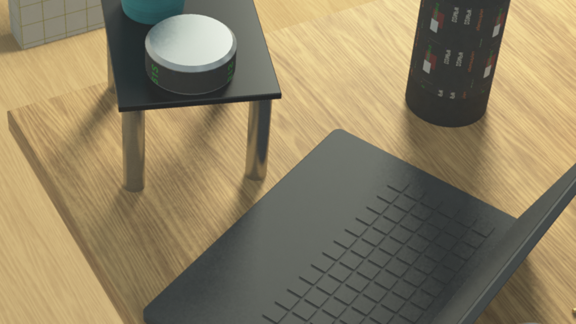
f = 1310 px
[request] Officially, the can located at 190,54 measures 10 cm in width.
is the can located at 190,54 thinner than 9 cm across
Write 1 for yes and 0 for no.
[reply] 0
